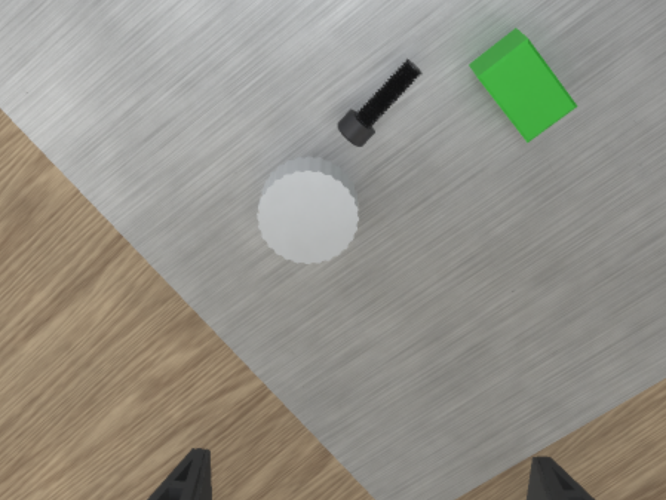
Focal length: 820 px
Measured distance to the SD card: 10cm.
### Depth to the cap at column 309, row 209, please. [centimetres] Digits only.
44.4

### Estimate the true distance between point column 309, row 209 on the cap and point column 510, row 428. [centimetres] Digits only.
20.7

